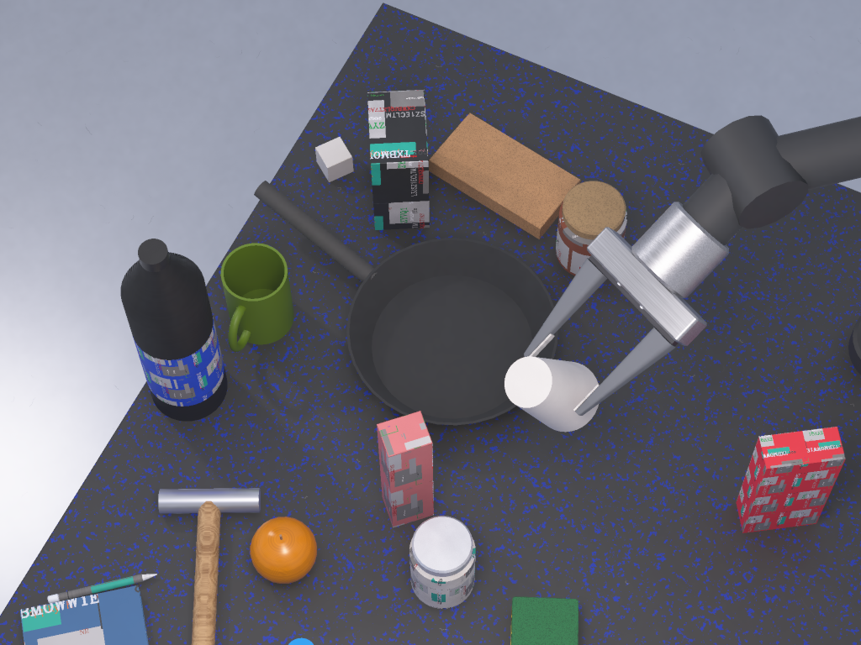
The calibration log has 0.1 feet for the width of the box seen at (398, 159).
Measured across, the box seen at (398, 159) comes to 0.1 feet.
